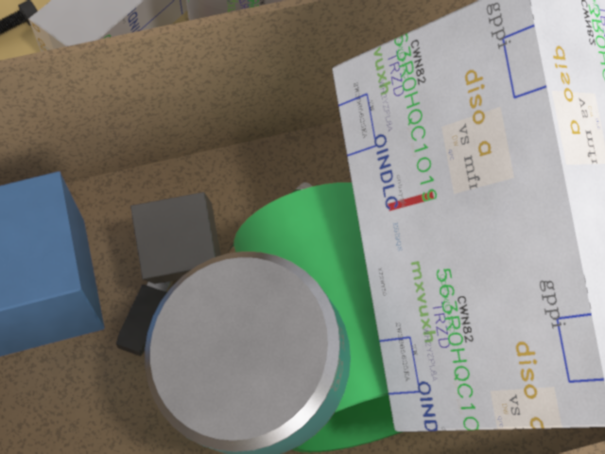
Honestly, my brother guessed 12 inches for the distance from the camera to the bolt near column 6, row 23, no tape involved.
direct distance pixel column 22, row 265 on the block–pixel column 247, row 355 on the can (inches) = 6
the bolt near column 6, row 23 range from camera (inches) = 24
